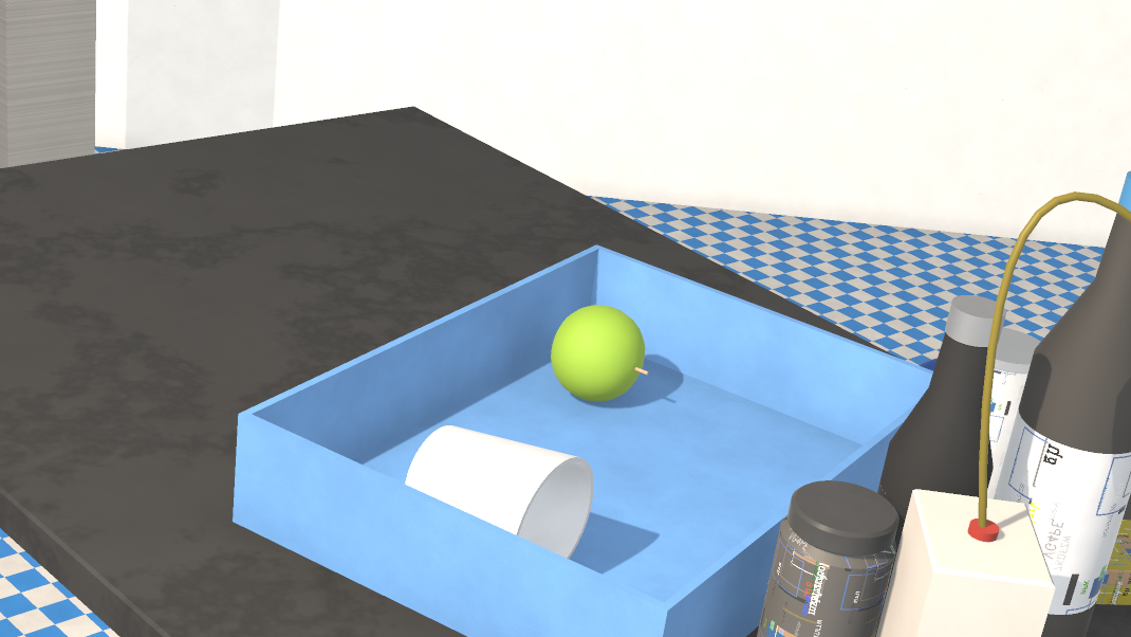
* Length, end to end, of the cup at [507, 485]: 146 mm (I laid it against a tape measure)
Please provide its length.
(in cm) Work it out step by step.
Real size ≈ 14.6 cm (from the question)
So the length is 14.6 cm.
